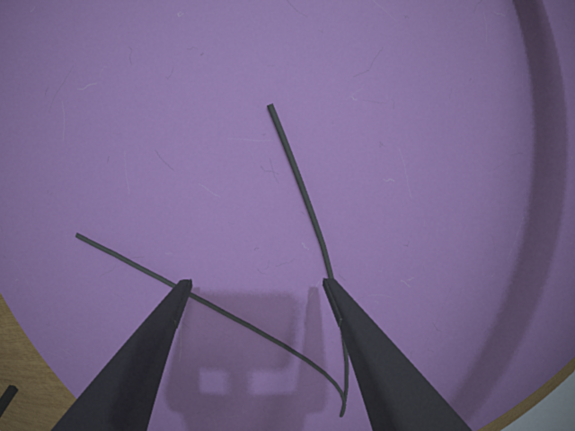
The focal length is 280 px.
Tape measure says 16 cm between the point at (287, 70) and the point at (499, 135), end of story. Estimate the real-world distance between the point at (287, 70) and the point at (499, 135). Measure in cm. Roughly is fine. 16
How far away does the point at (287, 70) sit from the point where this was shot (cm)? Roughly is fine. 14
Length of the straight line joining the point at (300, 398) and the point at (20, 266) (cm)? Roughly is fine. 26
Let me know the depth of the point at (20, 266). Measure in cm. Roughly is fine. 15
